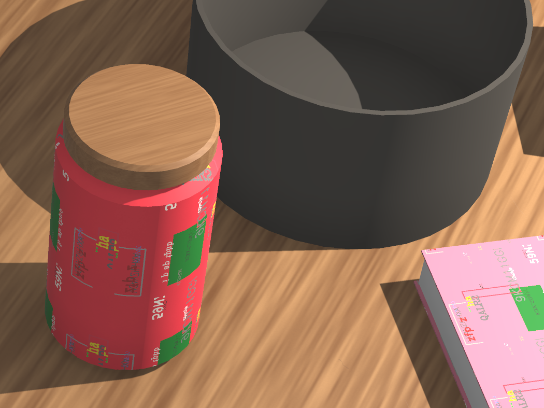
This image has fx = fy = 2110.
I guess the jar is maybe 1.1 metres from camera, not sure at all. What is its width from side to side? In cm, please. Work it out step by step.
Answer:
Depth ≈ 94.2 cm
Edge pixels: (51, 211), (212, 222)
Size in the image = √((212 - 51)² + (222 - 211)²) = 161 px
True size = depth × size in the image / focal length = 94.2 × 161 / 2110 = 7.2 cm
